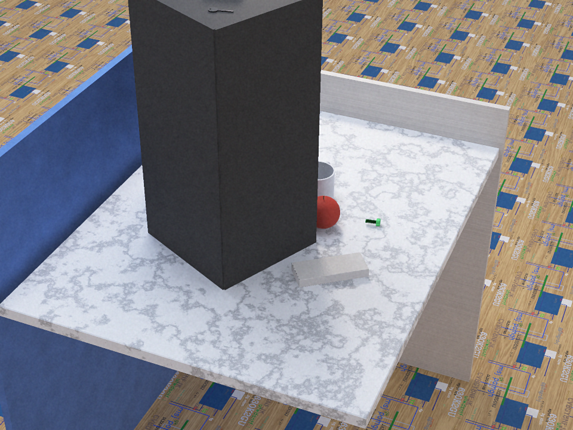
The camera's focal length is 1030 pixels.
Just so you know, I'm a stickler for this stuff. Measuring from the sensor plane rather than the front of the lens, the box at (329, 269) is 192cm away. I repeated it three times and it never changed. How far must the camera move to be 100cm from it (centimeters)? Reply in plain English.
That would be 92cm.

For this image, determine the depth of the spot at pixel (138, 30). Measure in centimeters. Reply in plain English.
Depth: 178cm.

